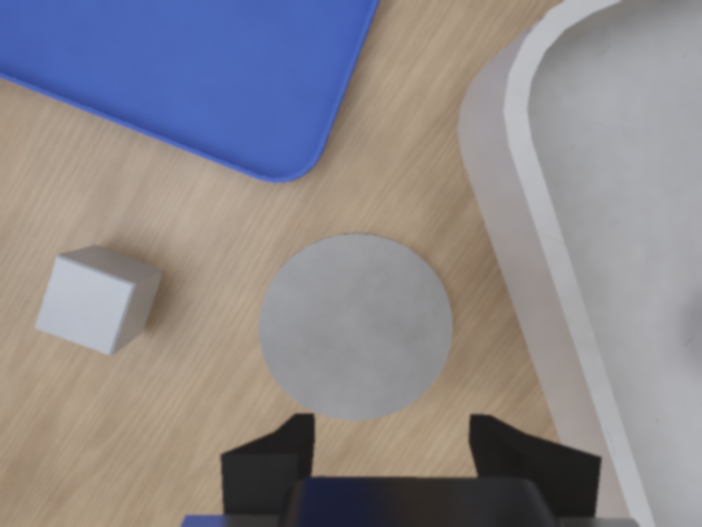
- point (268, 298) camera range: 0.24 m
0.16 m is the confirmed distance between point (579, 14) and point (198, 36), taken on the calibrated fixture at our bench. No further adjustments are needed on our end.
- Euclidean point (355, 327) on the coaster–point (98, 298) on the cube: 0.12 m
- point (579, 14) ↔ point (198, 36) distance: 0.16 m
